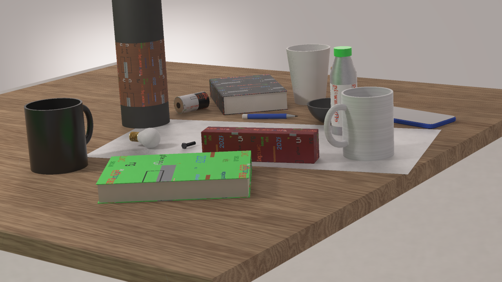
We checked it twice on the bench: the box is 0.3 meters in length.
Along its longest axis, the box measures 0.3 meters.
